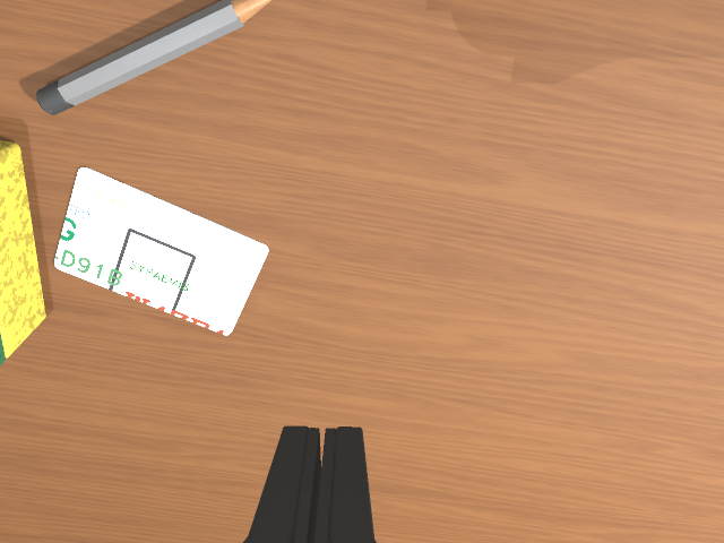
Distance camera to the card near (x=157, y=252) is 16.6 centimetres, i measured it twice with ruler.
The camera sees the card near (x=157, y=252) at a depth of 16.6 centimetres.
